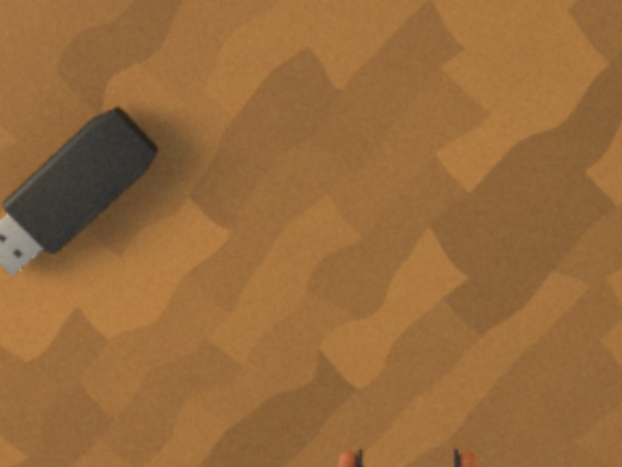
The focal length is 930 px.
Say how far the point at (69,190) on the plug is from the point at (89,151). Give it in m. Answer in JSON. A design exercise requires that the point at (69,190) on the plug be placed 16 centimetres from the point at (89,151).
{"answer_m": 0.011}
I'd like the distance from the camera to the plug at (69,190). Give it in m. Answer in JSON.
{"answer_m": 0.237}
